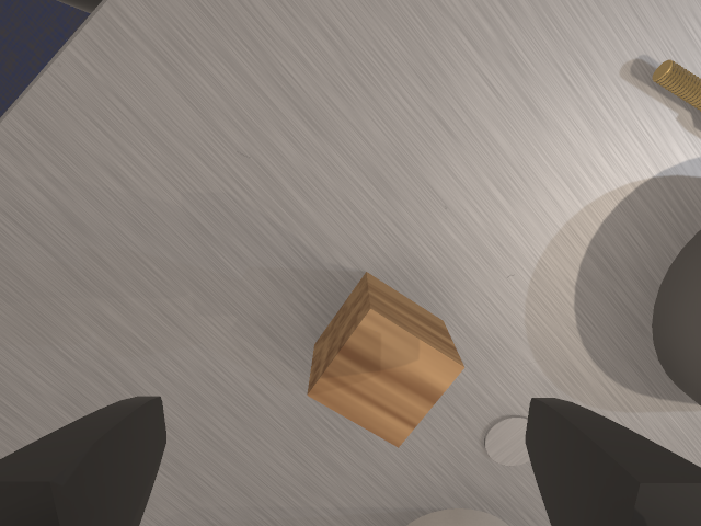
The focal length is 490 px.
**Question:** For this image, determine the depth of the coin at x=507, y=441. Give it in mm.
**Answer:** It's 213 mm away.

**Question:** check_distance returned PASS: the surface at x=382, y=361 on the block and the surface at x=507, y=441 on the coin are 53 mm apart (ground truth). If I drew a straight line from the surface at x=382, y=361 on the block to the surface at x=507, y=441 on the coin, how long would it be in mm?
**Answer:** 53 mm, going by the figure you gave.

